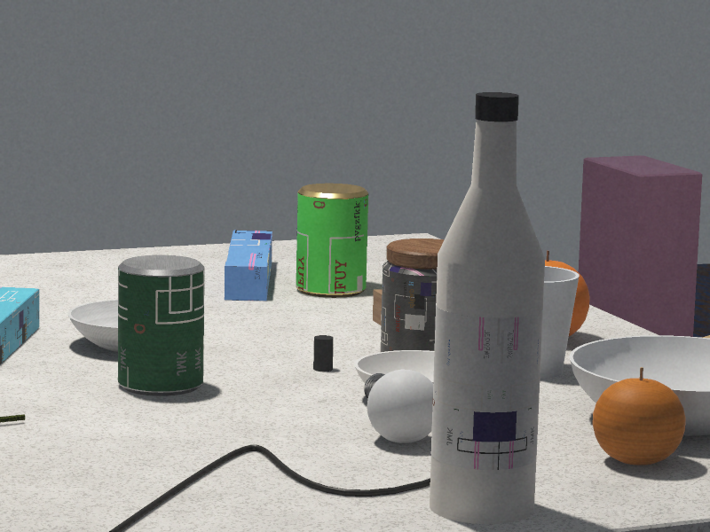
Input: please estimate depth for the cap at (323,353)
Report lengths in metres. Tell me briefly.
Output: Depth: 1.9 m.
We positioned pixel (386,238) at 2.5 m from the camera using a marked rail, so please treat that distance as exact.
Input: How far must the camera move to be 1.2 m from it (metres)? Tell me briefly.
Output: That would be 1.3 m.
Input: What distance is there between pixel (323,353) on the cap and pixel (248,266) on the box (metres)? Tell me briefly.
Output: 0.3 m
